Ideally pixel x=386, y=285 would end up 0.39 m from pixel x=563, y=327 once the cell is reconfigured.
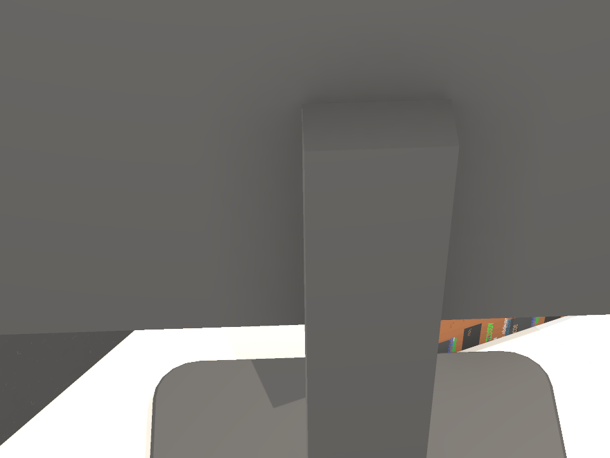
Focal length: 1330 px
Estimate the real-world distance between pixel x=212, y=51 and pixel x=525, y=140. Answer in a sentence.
I'd say 0.126 m.
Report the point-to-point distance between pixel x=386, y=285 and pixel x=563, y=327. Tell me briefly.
Around 0.274 m, point to point.
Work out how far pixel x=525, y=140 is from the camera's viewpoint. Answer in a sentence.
Its depth is about 0.511 m.
